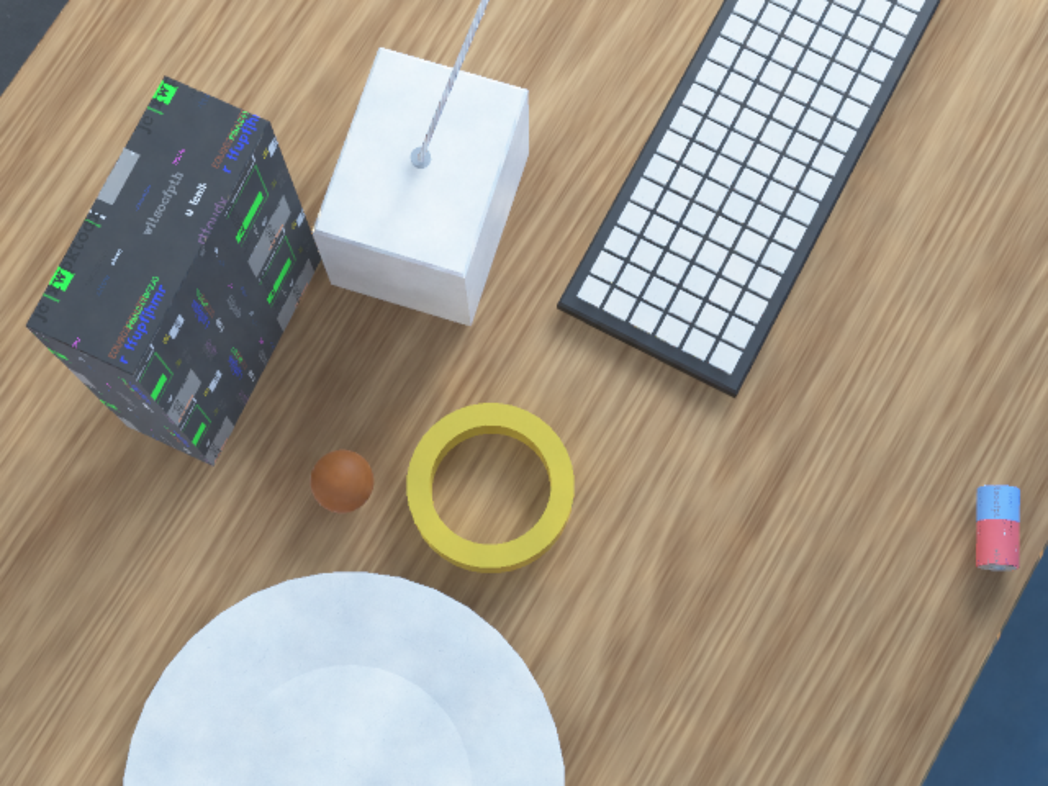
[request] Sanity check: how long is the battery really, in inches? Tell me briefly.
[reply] Around 2.1 inches, longest side.
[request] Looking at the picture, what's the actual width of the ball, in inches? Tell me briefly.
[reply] I'd say 1.5 inches.
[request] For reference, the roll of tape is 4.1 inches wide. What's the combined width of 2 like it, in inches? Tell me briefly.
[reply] It works out to 8.2 inches.
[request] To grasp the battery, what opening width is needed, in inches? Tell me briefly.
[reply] 1 inch wide.
